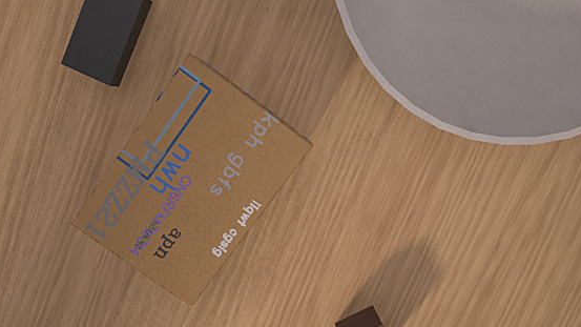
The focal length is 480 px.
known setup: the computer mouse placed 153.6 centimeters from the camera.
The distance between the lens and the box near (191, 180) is 20.1 centimeters.
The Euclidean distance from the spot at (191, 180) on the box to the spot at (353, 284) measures 10 centimeters.
